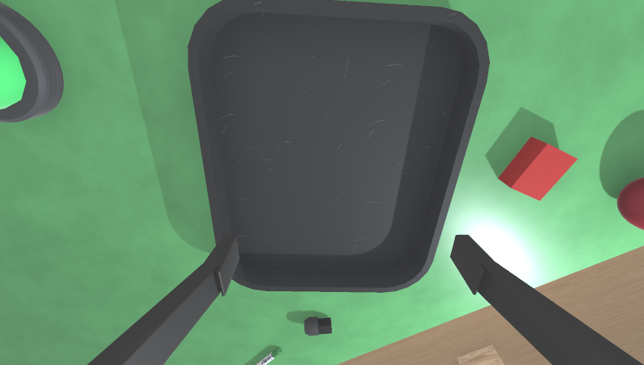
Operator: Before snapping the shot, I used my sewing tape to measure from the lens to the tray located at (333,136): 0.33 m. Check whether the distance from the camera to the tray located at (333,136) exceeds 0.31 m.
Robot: Yes.
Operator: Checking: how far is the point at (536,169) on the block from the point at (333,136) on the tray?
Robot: 0.25 m.
